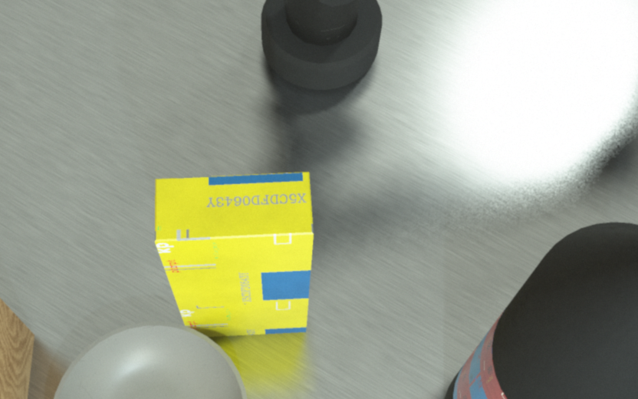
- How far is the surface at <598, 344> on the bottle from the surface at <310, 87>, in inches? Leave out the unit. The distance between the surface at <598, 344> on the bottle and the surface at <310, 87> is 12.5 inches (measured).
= 12.5
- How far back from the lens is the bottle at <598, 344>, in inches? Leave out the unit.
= 11.6
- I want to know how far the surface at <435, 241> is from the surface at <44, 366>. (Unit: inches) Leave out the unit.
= 9.5
